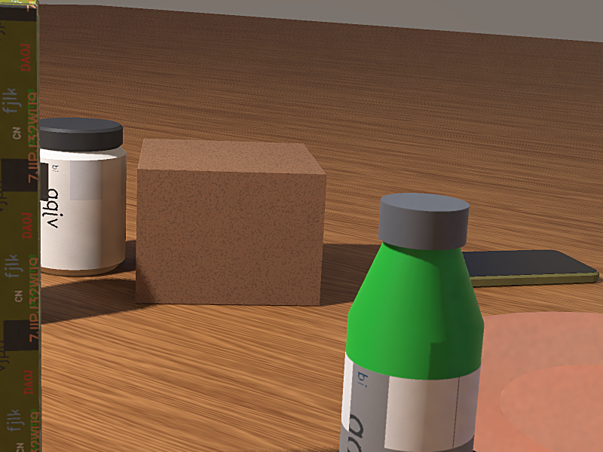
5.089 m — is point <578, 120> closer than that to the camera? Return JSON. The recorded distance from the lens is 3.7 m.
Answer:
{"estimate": true}
